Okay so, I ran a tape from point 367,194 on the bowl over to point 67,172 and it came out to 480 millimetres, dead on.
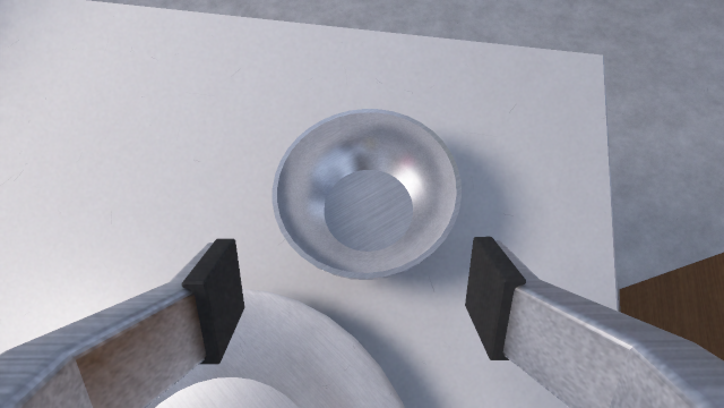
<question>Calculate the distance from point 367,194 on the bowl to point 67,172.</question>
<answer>480 millimetres</answer>
